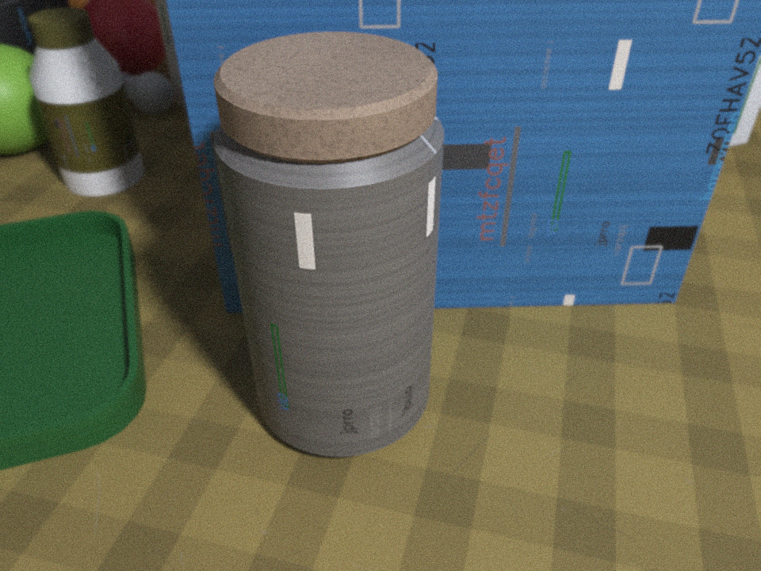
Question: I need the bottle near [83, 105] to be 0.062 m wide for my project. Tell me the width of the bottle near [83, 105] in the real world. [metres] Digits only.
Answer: 0.047

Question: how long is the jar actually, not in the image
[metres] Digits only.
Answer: 0.144

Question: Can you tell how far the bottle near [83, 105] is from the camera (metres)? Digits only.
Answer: 0.371

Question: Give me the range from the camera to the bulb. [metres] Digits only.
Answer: 0.473

